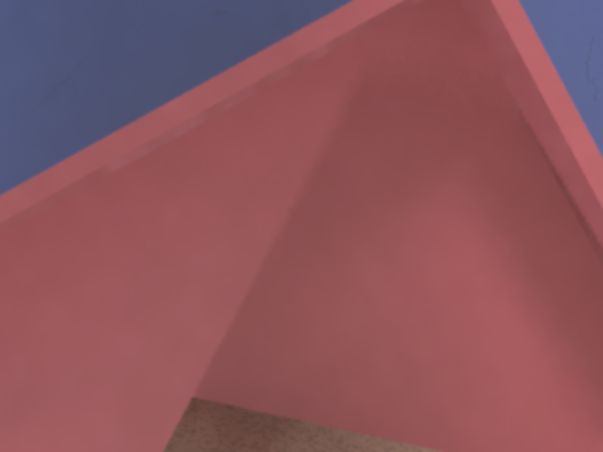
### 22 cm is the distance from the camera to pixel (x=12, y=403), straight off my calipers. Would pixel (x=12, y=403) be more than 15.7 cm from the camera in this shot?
yep

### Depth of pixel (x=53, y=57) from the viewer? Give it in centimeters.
21.1 cm

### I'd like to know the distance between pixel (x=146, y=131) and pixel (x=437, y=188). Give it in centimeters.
7.1 cm

